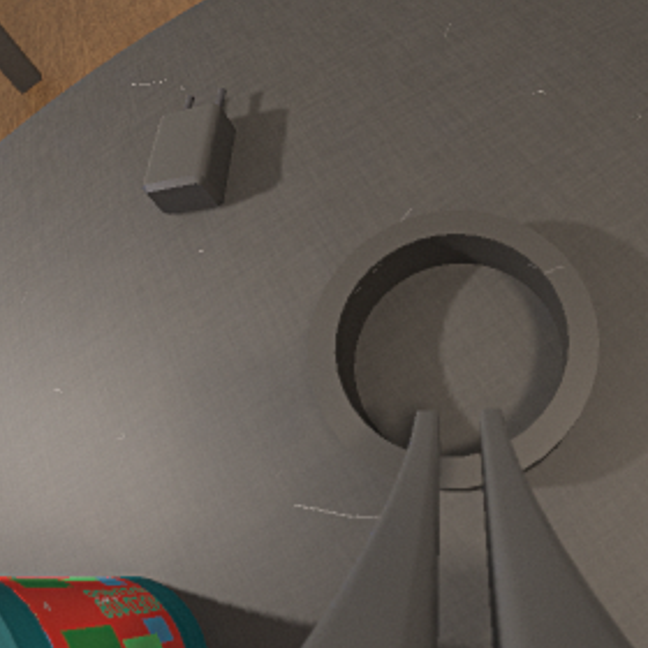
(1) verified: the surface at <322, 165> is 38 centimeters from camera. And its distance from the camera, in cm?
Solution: 38 centimeters, as you mentioned.
